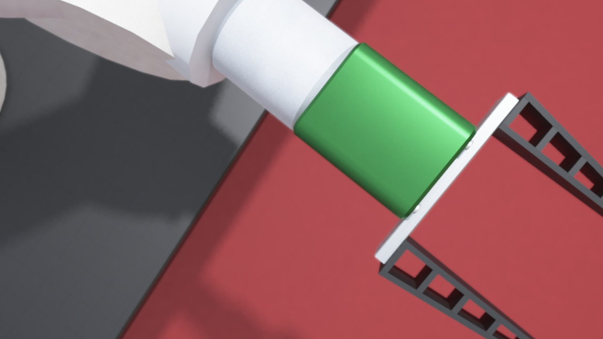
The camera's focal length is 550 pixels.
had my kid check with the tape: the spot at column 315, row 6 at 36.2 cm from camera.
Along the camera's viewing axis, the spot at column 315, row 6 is 36.2 cm out.
